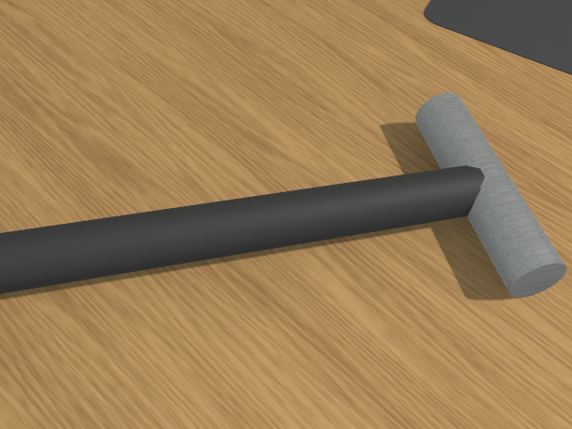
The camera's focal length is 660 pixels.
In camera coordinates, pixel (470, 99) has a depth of 39 centimetres.
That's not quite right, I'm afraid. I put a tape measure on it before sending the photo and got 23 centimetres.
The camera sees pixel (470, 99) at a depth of 23 centimetres.
